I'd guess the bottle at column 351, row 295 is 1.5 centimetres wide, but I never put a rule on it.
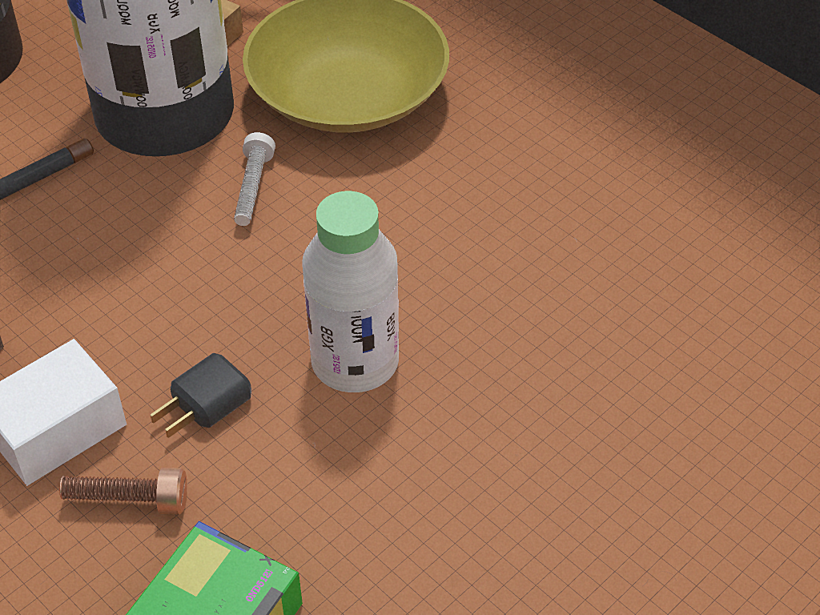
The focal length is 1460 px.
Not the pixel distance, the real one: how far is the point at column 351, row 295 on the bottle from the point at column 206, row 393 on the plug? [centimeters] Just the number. 9.9
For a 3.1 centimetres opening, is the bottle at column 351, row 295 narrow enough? No
